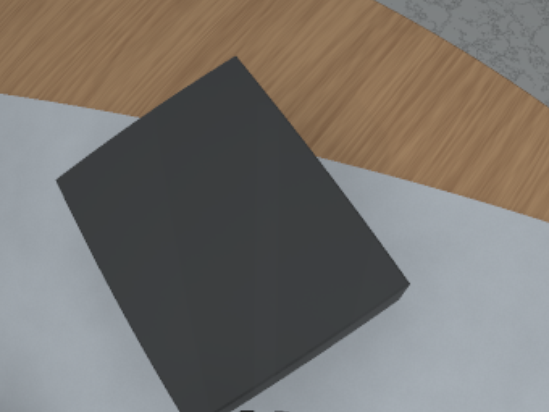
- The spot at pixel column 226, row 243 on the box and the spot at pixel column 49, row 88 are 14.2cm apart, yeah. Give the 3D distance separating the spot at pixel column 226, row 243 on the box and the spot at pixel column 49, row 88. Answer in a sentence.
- The 3D distance between the spot at pixel column 226, row 243 on the box and the spot at pixel column 49, row 88 comes to 14.2cm.
